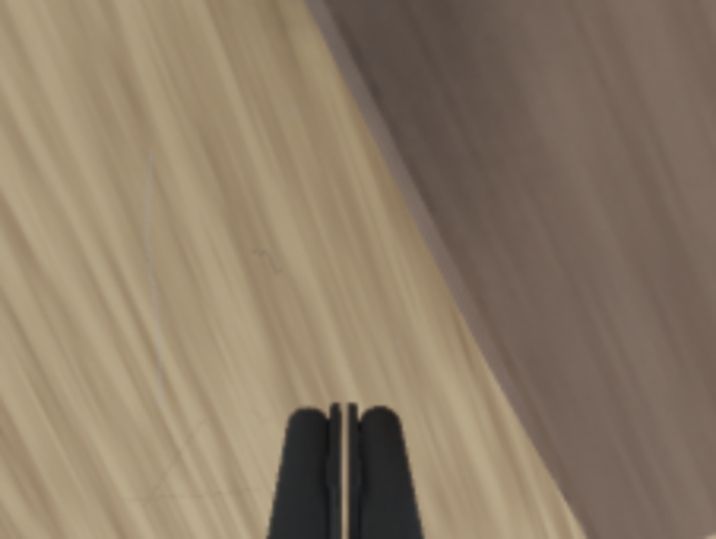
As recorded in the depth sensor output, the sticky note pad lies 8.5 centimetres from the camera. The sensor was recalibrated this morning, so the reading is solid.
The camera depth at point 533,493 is 14.2 centimetres.
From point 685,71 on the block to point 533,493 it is 10.3 centimetres.
